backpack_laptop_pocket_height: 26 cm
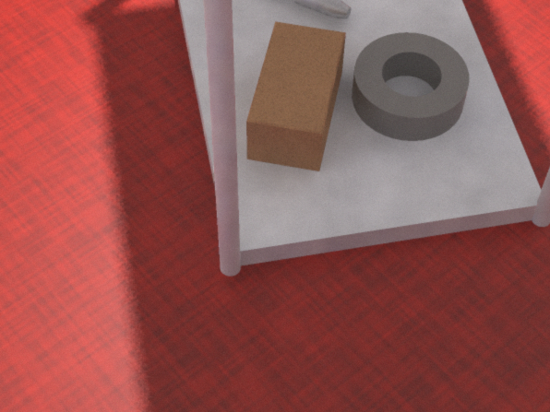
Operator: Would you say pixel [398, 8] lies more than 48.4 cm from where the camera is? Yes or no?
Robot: Yes.
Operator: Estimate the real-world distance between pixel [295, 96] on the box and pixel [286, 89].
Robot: 0.6 cm.
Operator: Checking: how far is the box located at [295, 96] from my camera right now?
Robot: 52.2 cm.
